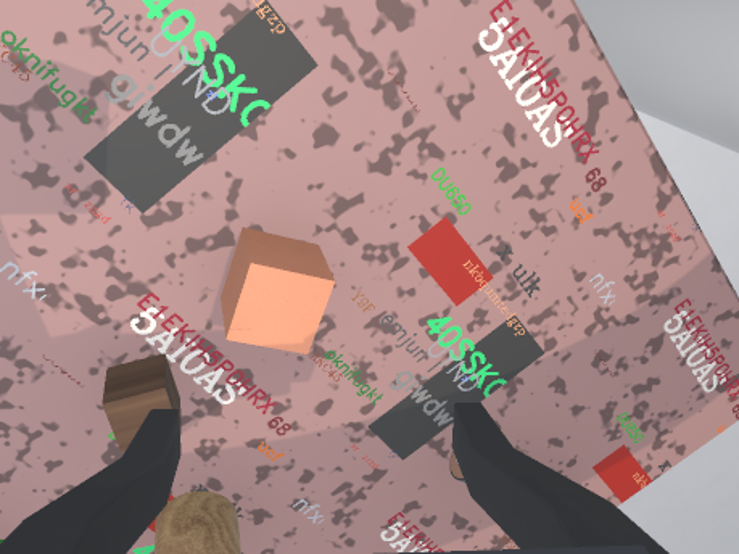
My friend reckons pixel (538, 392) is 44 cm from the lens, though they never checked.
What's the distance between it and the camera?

31.8 cm

